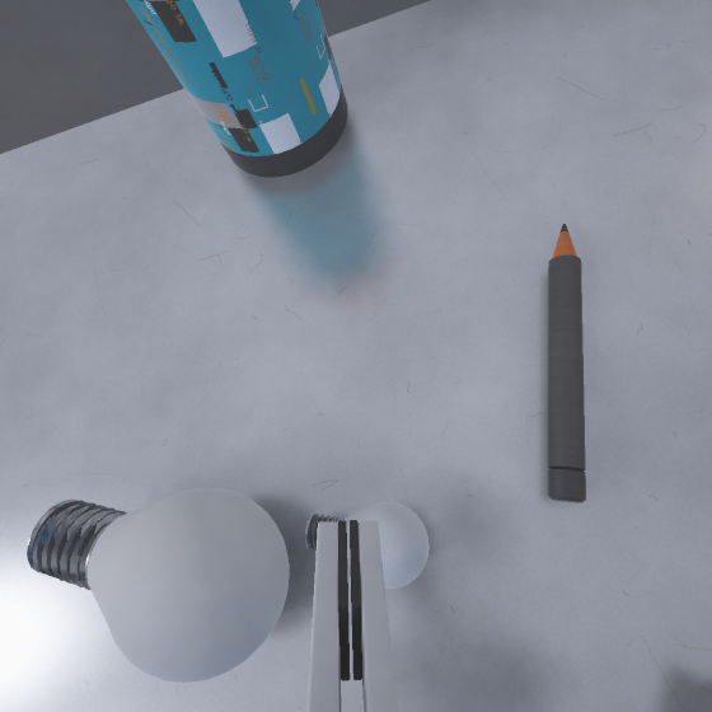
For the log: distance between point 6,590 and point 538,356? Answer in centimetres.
The straight-line distance between point 6,590 and point 538,356 is 23.5 cm.
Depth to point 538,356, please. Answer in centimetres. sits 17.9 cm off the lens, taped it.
The depth of point 538,356 is 17.9 cm.
